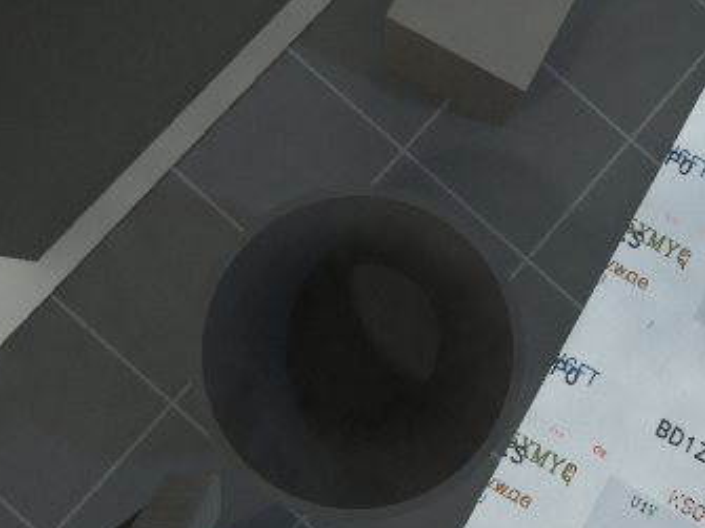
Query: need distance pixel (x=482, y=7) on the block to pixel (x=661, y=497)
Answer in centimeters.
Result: Approximately 18 centimetres.
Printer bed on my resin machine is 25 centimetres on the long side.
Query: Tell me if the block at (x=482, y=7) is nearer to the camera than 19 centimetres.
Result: no
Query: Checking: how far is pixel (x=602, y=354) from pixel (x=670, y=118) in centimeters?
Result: approx 9 centimetres
